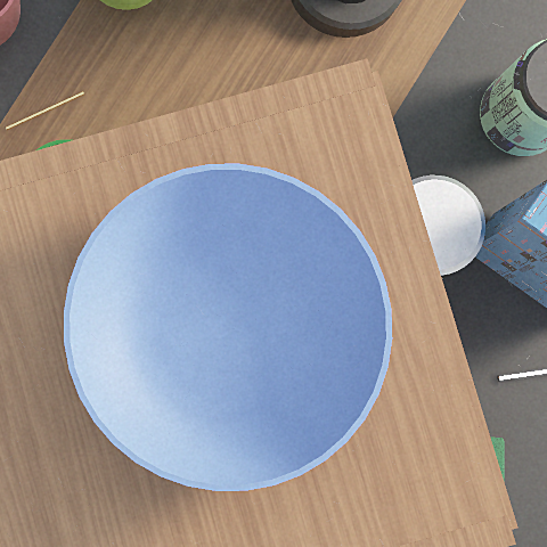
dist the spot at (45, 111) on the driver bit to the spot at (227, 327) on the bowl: 0.56 meters.
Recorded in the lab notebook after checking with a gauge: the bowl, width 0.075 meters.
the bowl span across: 0.075 meters.
